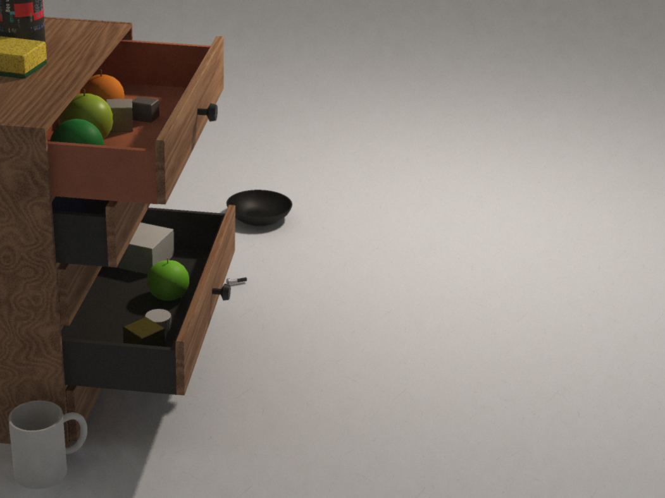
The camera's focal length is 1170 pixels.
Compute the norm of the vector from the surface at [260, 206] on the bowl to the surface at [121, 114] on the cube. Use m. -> 0.77 metres.
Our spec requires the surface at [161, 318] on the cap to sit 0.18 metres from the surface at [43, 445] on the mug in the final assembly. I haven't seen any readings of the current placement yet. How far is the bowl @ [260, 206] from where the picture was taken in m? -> 2.5 metres.
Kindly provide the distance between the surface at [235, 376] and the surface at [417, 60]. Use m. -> 1.74 metres.
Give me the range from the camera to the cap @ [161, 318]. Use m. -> 1.83 metres.
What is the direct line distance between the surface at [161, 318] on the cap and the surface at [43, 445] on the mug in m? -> 0.3 metres.
